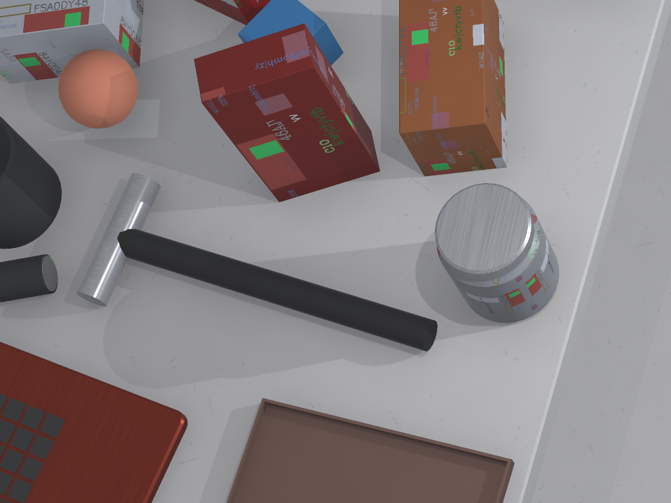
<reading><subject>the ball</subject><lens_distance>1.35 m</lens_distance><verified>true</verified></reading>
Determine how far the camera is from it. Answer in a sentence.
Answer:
Seen from the camera, the ball lies at a depth of 1.35 m.
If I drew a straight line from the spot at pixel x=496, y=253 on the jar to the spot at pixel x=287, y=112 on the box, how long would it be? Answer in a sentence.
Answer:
The vector from the spot at pixel x=496, y=253 on the jar to the spot at pixel x=287, y=112 on the box has a length of 0.17 m.
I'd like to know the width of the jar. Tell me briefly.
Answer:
The width of the jar is 0.07 m.
